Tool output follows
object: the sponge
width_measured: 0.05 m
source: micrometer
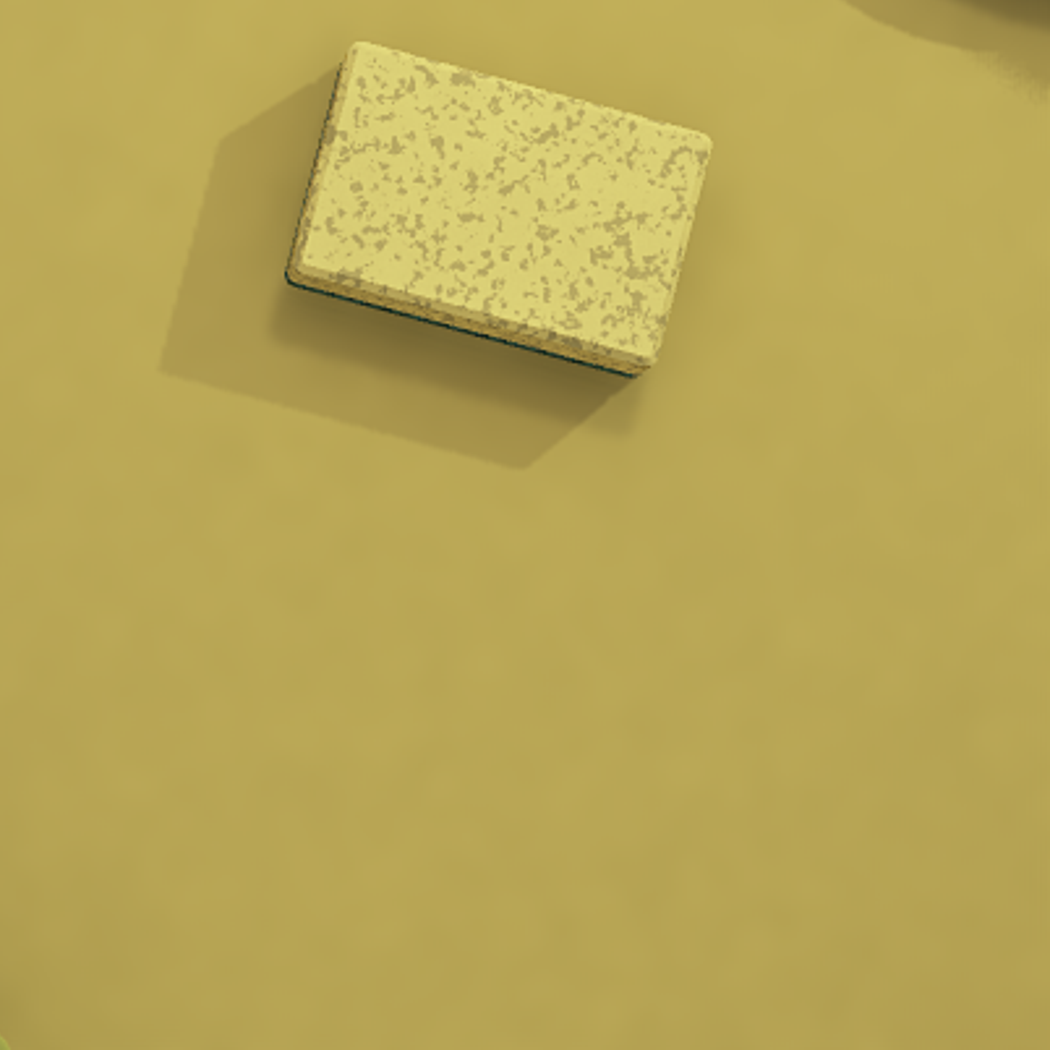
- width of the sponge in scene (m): 0.05
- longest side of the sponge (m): 0.07
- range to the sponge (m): 1.08
